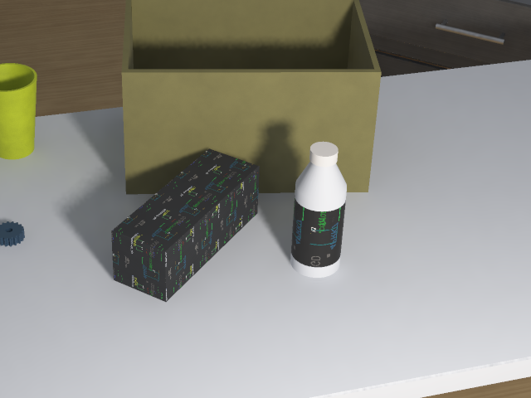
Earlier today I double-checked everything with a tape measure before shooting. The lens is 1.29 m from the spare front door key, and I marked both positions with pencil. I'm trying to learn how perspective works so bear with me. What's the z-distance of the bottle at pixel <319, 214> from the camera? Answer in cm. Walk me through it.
True span ≈ 5.5 cm
Endpoints: (293, 207), (344, 211)
Apparent span = √((344 − 293)² + (211 − 207)²) = 51 px
Focal length ≈ 1170 px
Distance = focal length × true span / apparent span = 1170 × 5.5 / 51 = 126.2 cm
